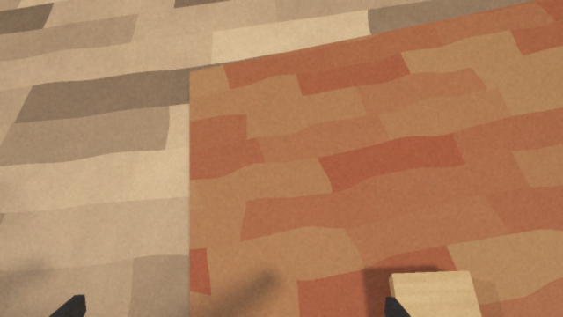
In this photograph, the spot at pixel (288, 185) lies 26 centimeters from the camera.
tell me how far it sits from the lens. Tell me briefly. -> The depth of the spot at pixel (288, 185) is 26 centimeters.
